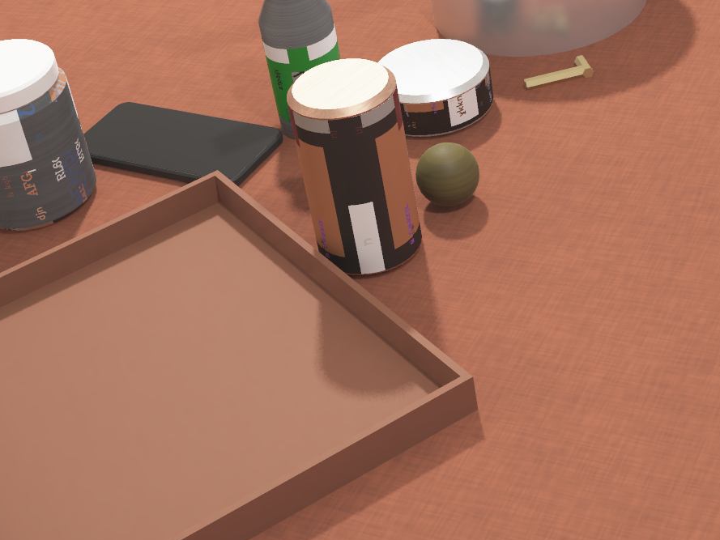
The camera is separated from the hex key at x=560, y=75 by 116.3 cm.
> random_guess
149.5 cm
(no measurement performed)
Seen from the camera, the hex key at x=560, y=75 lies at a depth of 116.3 cm.
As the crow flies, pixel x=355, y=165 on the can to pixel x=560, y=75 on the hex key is 25.8 cm.
